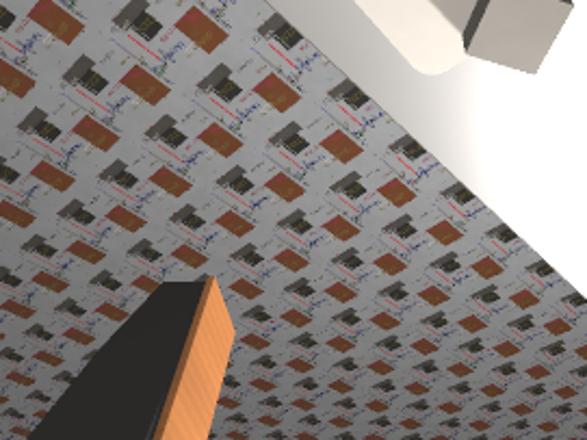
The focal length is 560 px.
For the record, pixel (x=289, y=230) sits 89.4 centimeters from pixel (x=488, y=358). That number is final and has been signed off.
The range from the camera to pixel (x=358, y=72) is 34.3 centimeters.
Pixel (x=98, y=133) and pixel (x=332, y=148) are 53.8 centimeters apart.
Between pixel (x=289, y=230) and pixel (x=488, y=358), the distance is 89.4 centimeters.
